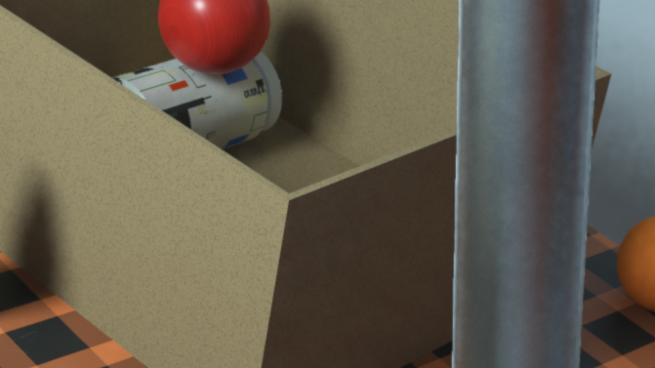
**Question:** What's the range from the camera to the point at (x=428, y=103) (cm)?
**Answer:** 121.4 cm.

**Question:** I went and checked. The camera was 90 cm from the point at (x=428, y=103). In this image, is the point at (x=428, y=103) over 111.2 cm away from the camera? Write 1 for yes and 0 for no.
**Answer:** 0

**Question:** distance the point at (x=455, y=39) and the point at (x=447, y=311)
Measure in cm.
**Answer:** 15.4 cm.

